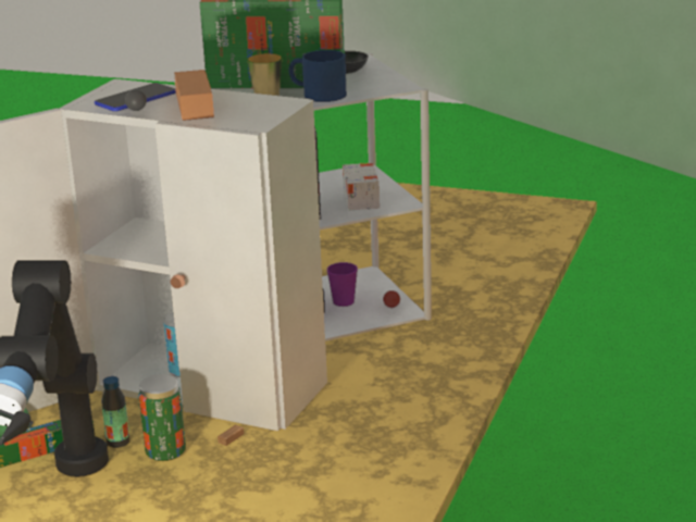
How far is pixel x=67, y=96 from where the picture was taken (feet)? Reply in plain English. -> The distance between the lens and pixel x=67, y=96 is 24.7ft.
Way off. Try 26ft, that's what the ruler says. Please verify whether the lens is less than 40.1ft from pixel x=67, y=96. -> yes
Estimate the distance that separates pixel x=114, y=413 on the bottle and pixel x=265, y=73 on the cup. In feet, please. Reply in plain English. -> A straight line from pixel x=114, y=413 on the bottle to pixel x=265, y=73 on the cup would be 2.6ft long.
